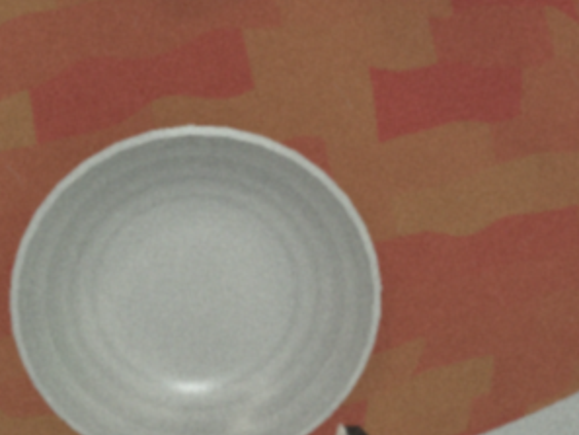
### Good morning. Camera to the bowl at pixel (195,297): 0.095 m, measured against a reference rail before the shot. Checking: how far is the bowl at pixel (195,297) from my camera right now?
0.095 m

